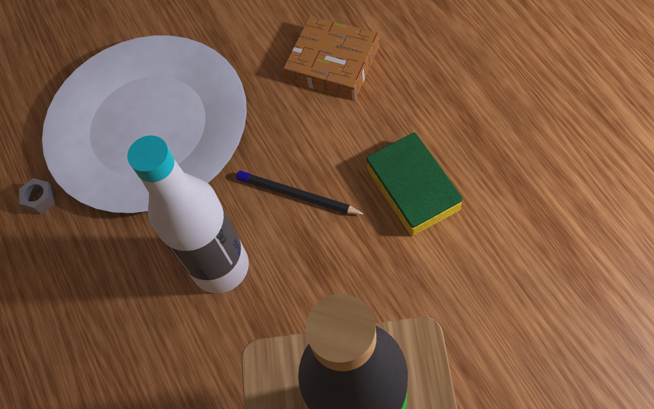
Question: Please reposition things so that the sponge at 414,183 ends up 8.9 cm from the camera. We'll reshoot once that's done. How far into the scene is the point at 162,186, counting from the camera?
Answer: 52.6 cm

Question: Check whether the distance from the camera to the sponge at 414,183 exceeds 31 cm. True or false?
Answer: true

